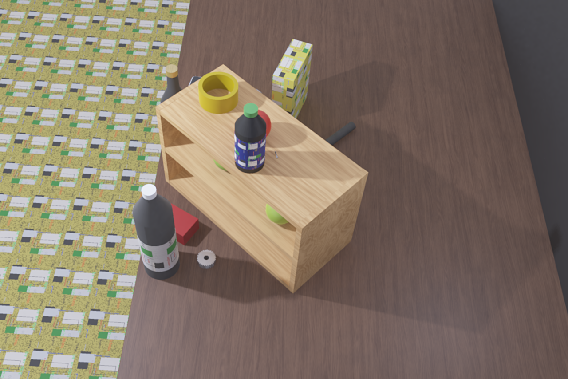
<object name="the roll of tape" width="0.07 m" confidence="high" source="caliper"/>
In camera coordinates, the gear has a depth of 1.25 m.
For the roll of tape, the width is 0.07 m.
